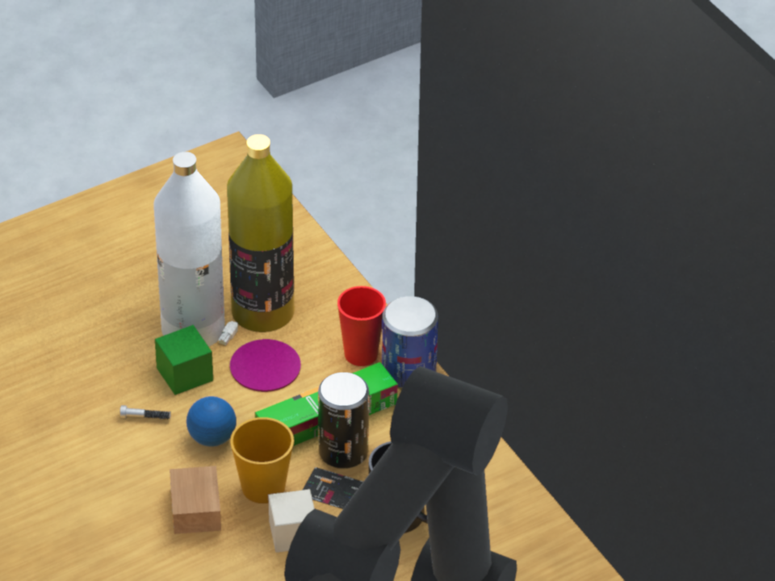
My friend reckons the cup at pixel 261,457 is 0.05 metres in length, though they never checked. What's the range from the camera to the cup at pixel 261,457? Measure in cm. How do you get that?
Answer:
Physical size ≈ 11.1 cm
Endpoints: (262, 417), (262, 503)
Size in pixels = 503 − 417 = 86 px
Focal length ≈ 2790 px
Depth = focal length × physical size ÷ size in pixels = 2790 × 11.1 ÷ 86 = 360.1 cm
